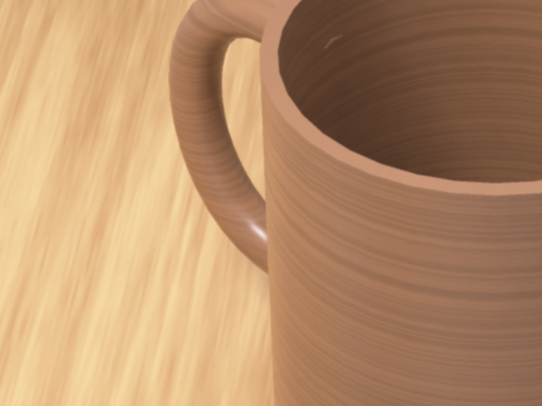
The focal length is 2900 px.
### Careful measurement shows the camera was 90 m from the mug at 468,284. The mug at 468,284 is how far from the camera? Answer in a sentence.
Roughly 0.455 m. The 90 m figure must have the wrong number or unit.

